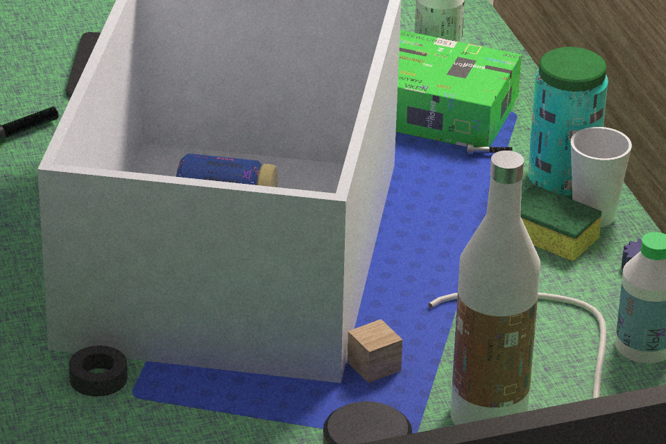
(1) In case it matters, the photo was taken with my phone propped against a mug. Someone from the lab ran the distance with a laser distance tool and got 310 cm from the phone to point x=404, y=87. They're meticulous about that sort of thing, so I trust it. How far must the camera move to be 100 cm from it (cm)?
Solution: 210 cm
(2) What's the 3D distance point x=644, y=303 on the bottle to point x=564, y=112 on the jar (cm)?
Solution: 34 cm
